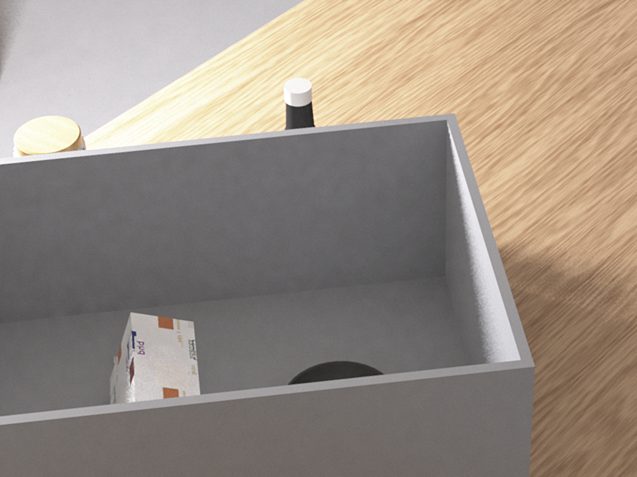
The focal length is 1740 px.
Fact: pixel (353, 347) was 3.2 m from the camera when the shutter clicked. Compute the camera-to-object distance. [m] That's 3.2 m.
